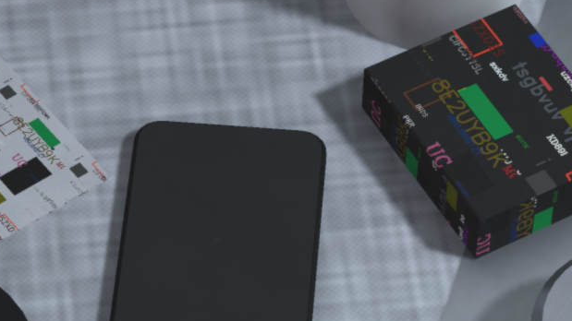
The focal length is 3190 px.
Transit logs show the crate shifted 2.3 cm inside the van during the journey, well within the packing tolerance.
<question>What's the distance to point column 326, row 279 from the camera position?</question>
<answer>125 cm</answer>
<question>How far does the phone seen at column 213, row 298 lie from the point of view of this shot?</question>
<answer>123 cm</answer>
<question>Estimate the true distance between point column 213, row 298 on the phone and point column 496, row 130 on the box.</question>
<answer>13 cm</answer>
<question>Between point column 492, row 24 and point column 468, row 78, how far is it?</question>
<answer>3 cm</answer>
